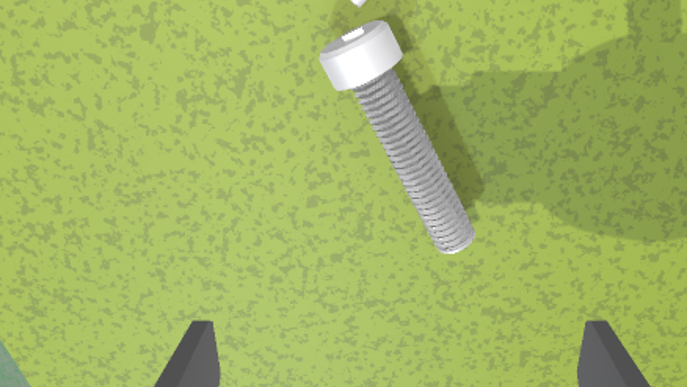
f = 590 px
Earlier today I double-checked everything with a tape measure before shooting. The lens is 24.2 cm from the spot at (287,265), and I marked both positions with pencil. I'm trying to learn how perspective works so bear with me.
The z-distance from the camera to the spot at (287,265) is 24.2 cm.
